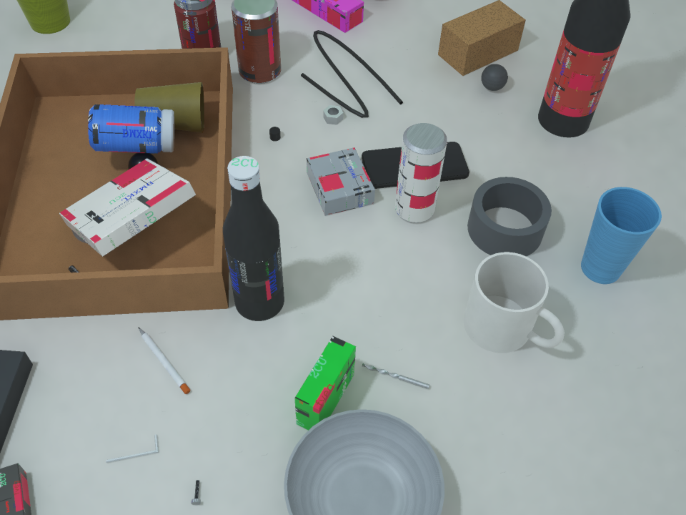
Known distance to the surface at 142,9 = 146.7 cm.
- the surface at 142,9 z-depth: 146.7 cm.
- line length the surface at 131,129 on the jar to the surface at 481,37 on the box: 62.8 cm.
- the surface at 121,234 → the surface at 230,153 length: 27.3 cm.
